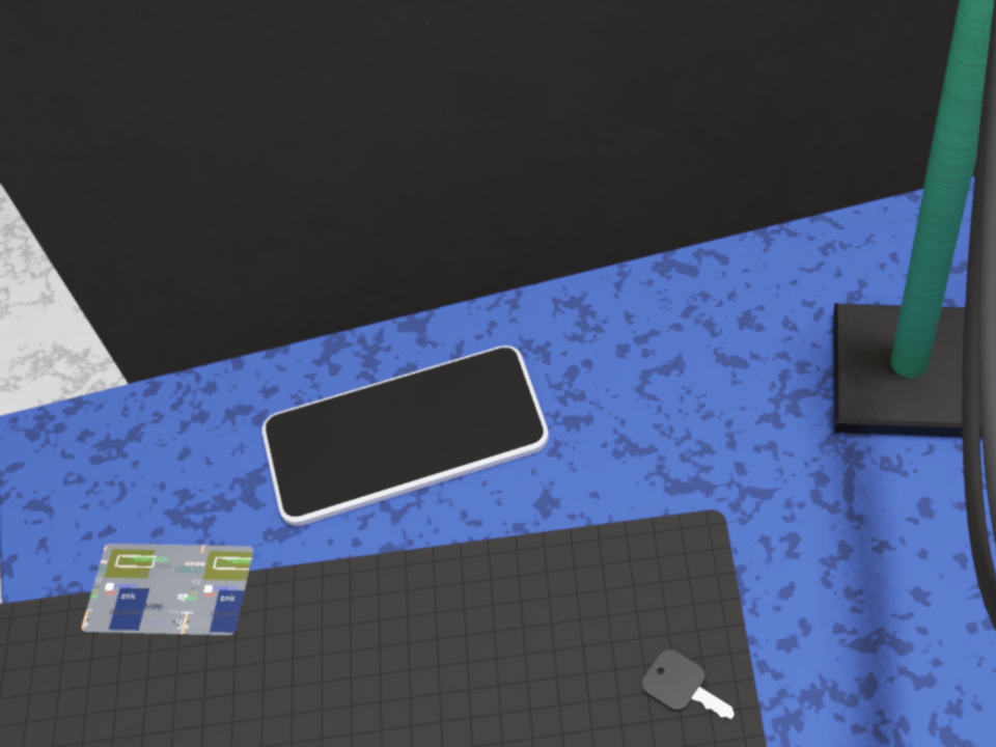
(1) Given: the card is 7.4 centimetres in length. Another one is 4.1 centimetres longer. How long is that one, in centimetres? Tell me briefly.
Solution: It works out to 11.5 centimetres.
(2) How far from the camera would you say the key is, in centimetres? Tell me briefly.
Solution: Depth: 63.8 centimetres.
